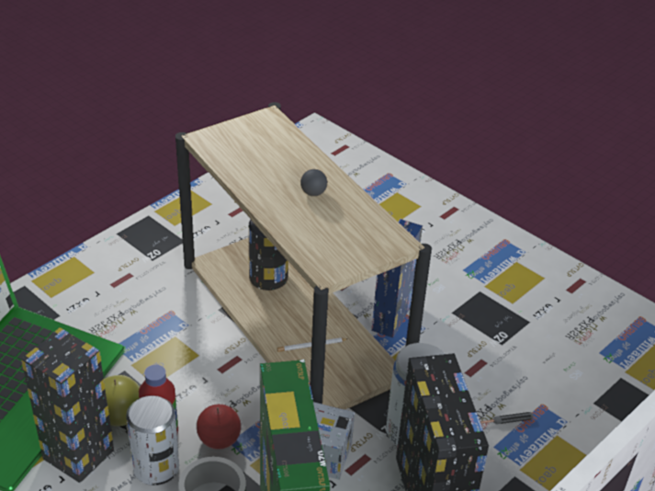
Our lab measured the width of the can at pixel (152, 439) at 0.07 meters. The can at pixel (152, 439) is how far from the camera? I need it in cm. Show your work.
Real size = 7.0 cm (from the question)
Endpoints: (129, 442), (176, 438)
Apparent size = √((176 - 129)² + (442 - 438)²) = 47 px
Focal length ≈ 1080 px
Distance from the camera = focal length · real size / apparent size = 1080 · 7.0 / 47 = 160.9 cm
